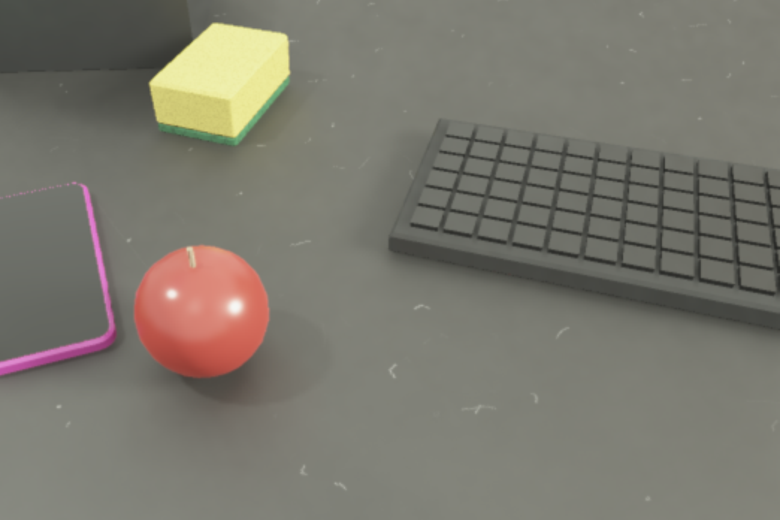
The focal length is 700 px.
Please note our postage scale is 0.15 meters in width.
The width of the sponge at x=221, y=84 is 0.091 meters.
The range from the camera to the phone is 0.39 meters.
